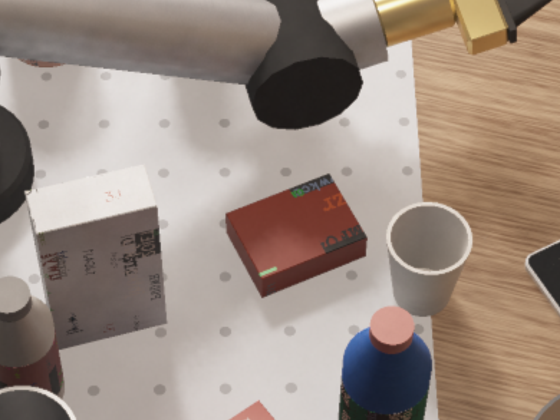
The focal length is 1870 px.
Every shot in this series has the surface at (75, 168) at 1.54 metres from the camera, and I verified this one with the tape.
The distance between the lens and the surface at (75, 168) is 1.54 metres.
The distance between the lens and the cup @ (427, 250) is 1.47 metres.
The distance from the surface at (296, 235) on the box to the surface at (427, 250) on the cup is 0.1 metres.
